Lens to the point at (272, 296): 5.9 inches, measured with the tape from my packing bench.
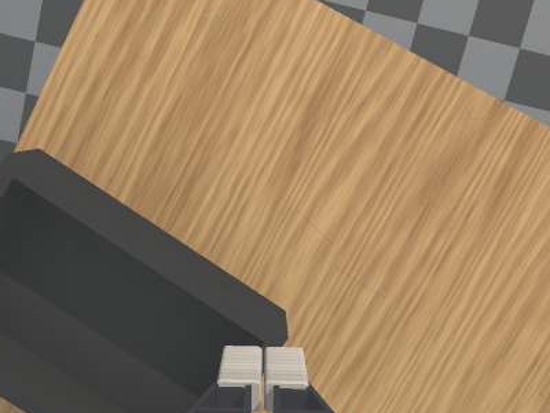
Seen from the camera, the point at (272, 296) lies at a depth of 5.9 inches.
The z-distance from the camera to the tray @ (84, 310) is 5.8 inches.
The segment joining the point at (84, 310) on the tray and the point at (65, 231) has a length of 0.9 inches.
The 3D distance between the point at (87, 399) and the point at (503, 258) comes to 4.7 inches.
